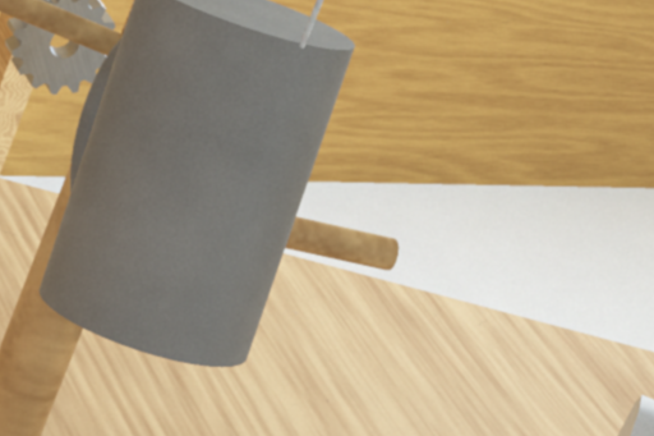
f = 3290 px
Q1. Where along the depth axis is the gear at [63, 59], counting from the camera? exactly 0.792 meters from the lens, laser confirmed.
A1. 0.792 meters

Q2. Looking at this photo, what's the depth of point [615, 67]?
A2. About 4.063 meters

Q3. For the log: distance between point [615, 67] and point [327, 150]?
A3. About 0.523 meters

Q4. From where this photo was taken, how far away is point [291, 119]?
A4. About 0.67 meters

